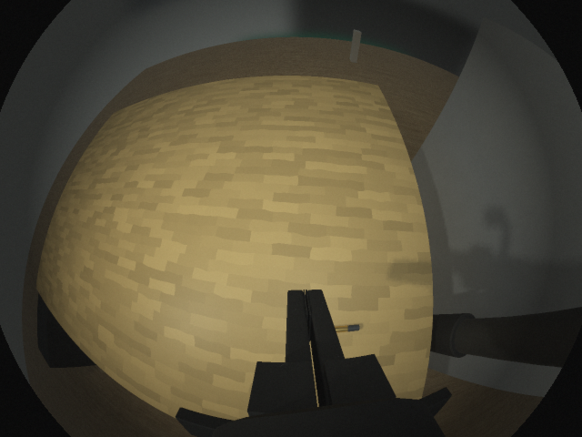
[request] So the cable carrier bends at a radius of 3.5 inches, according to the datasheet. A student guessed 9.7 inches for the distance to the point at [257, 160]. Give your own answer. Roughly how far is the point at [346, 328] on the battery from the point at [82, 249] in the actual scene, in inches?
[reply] About 27.8 inches.
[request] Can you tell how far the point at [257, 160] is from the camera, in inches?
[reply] About 15.7 inches.
